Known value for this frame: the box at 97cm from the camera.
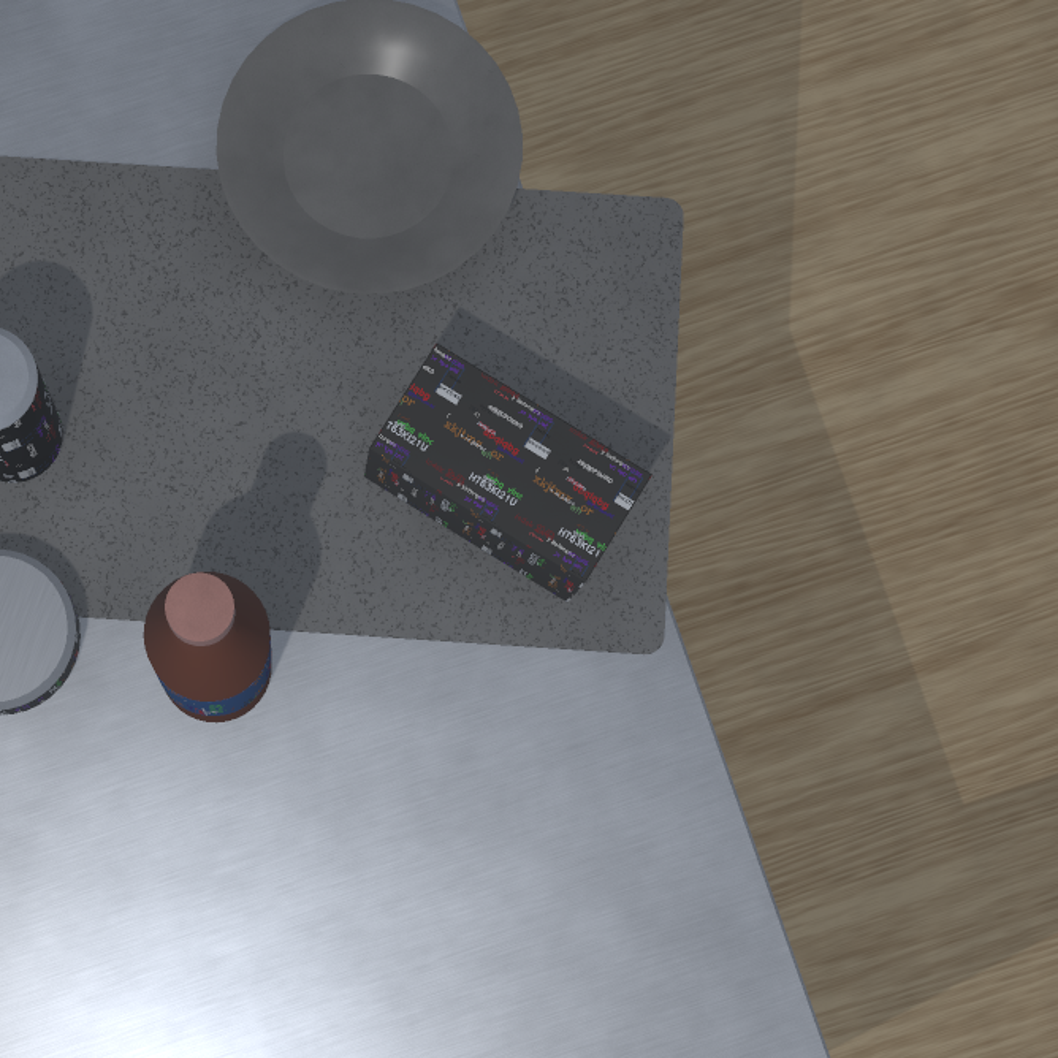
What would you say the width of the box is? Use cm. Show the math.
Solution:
Depth = 97.0 cm (as stated)
Edges: (463, 538), (543, 408)
Size in pixels = sqrt((543 - 463)^2 + (538 - 408)^2) = 153 px
Focal length ≈ 2240 px
True size = depth * size in pixels / focal length = 97.0 * 153 / 2240 = 6.6 cm
